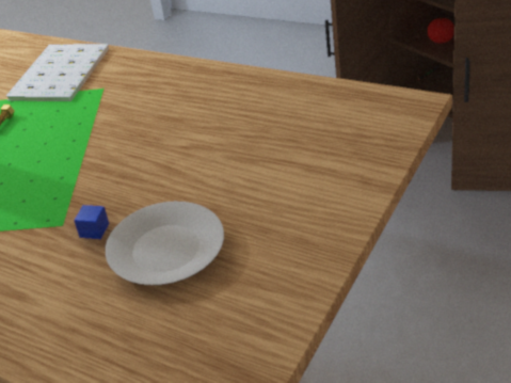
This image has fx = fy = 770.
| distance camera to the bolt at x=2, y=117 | 156.2 cm |
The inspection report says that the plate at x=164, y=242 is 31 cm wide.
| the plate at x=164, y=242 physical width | 31 cm |
